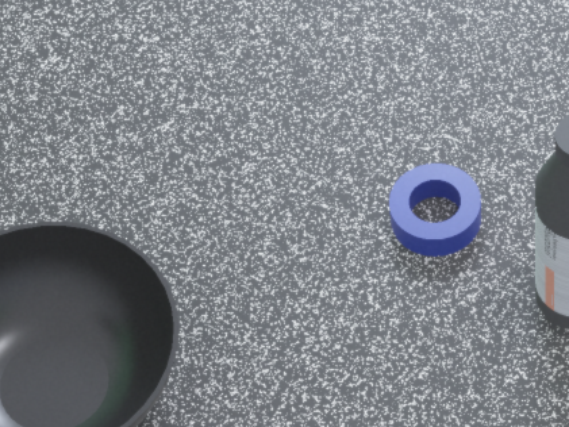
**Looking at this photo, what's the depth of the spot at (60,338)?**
1.4 m

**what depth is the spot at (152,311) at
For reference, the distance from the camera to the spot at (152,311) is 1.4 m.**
1.4 m

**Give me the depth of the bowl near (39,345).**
1.4 m

